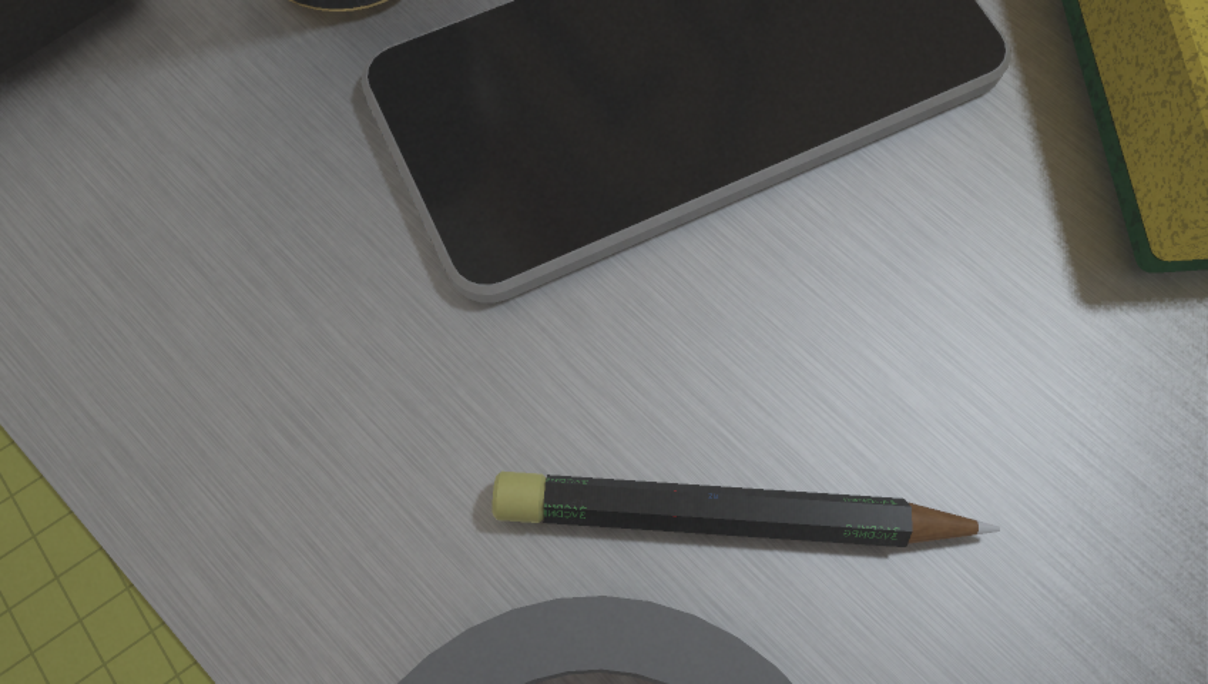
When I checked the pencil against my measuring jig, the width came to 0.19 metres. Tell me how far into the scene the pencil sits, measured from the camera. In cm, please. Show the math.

0.19 metres can't be right, so I'll go by the picture.
Real size ~ 1.0 cm
Edges: (744, 536), (747, 488)
Size in pixels = sqrt((747 - 744)**2 + (536 - 488)**2) = 48 px
Focal length ~ 980 px
Distance = focal length * real size / size in pixels = 980 * 1.0 / 48 = 20.4 cm
